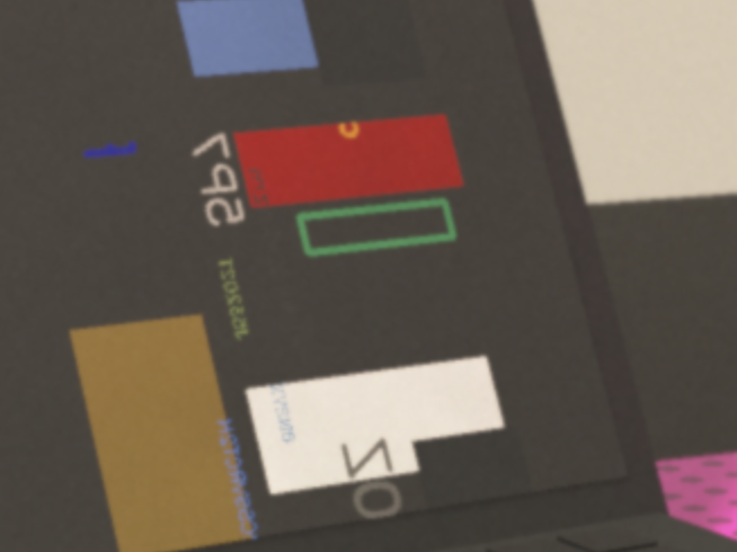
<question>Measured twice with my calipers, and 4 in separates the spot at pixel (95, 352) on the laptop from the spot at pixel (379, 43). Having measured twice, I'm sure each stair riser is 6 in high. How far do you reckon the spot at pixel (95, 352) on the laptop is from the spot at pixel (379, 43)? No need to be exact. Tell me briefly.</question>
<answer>I get 4 in.</answer>
